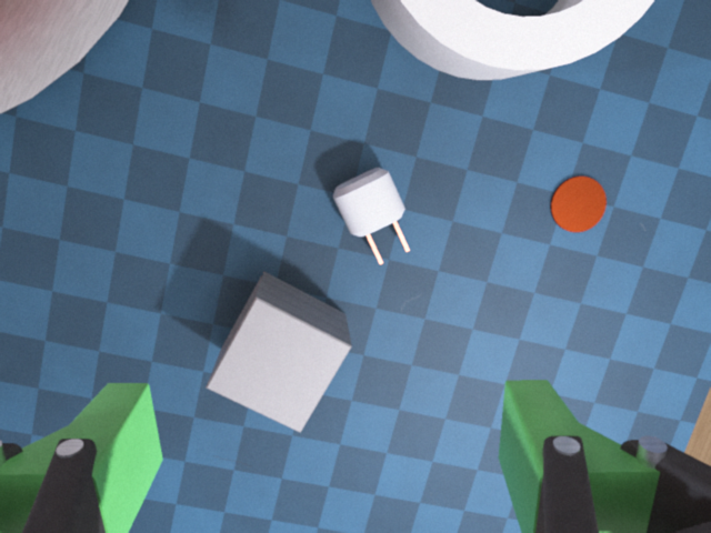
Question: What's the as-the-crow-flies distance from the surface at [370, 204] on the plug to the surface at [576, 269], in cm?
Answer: 10.8cm.

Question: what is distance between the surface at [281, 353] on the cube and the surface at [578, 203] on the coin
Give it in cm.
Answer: 15cm.

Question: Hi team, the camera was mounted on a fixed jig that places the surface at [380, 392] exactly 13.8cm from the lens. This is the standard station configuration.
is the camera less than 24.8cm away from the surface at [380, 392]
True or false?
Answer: True.

